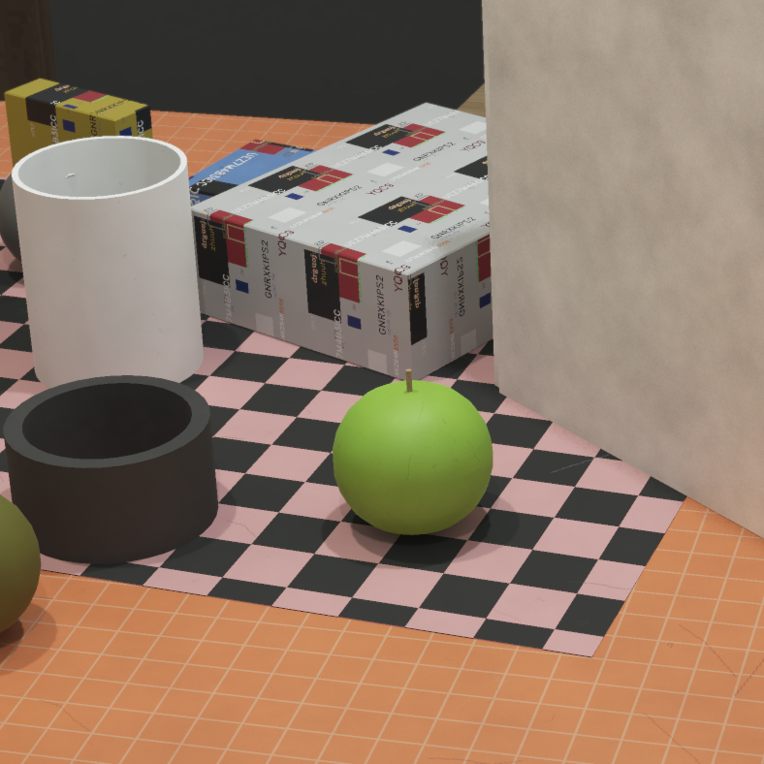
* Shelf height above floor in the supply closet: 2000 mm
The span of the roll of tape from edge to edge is 90 mm.
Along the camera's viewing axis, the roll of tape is 1150 mm out.
